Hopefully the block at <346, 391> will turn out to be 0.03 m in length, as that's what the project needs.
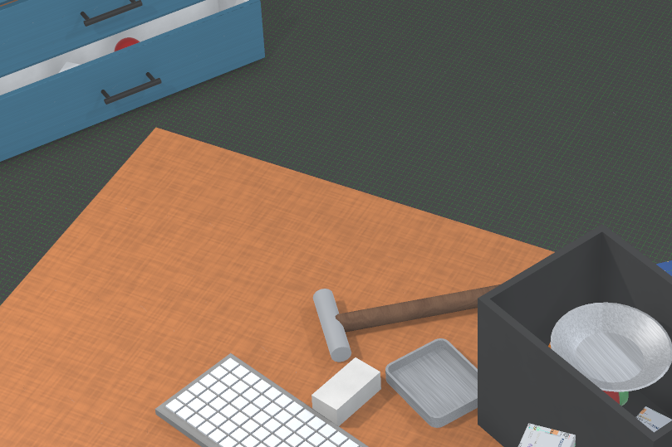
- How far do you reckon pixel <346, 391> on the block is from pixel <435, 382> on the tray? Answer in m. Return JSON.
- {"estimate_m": 0.12}
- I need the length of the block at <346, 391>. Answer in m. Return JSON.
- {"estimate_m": 0.09}
